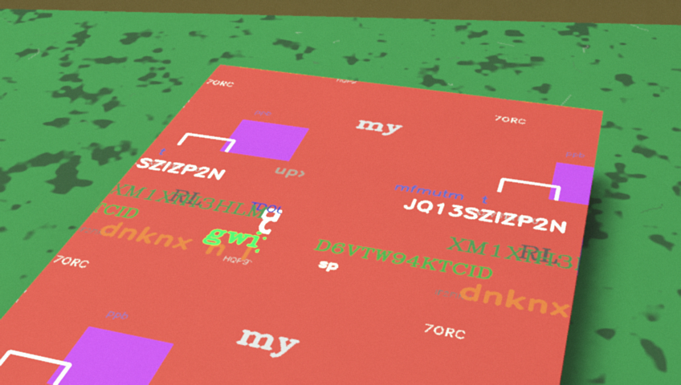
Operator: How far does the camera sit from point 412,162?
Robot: 25.1 centimeters
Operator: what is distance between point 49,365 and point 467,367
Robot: 8.5 centimeters
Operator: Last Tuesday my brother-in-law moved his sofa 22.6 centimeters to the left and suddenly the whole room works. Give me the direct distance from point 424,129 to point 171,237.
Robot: 7.9 centimeters
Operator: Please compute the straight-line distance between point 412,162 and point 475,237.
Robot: 3.5 centimeters
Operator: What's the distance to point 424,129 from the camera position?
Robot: 26.4 centimeters
